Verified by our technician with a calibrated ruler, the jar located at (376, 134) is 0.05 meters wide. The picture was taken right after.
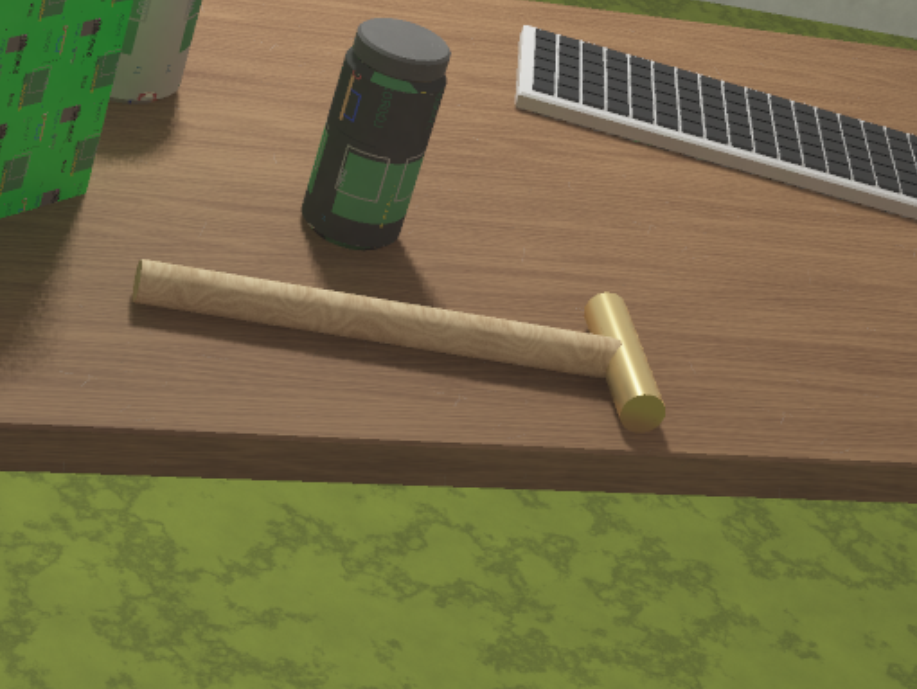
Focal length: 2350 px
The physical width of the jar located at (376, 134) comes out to 0.05 meters.
